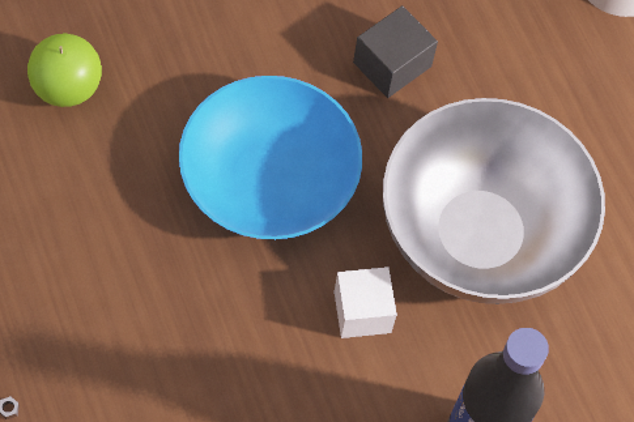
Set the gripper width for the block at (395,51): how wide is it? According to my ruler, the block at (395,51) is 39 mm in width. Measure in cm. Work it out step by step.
Actual span: about 3.9 cm, as given
There's nothing to calculate: the width is 3.9 cm.
